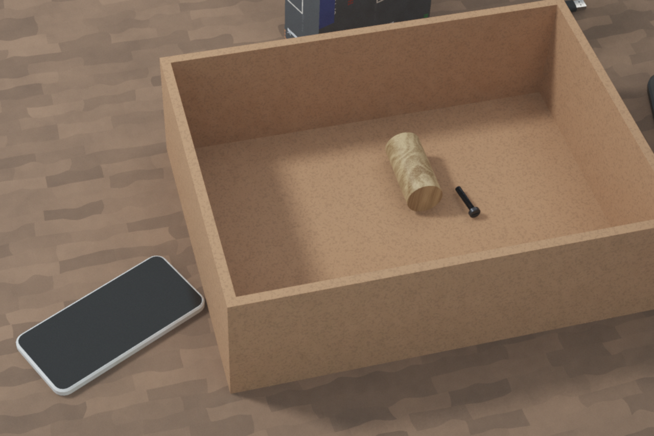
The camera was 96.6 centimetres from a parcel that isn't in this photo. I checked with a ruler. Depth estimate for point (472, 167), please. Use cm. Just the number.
133.9

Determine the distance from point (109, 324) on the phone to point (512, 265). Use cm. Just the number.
35.4

